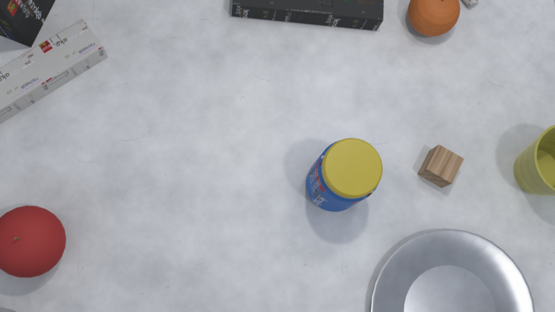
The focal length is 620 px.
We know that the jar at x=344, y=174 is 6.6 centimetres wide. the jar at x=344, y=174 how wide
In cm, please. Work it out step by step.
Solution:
Real size ~ 6.6 cm (as stated)
No estimate is needed, so the answer is 6.6 cm.
